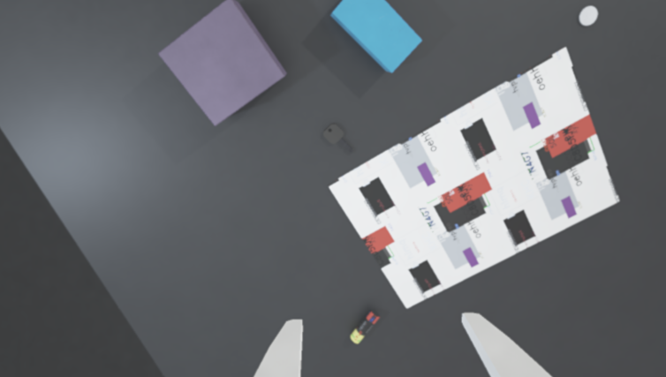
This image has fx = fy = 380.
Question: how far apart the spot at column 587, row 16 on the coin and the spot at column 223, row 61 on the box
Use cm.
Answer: 37.6 cm

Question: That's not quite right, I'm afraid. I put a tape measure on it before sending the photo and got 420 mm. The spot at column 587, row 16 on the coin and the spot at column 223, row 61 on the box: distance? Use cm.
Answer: 42 cm

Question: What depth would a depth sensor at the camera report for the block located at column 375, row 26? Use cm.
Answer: 40.4 cm

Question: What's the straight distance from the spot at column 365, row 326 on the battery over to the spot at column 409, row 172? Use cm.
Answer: 24.2 cm

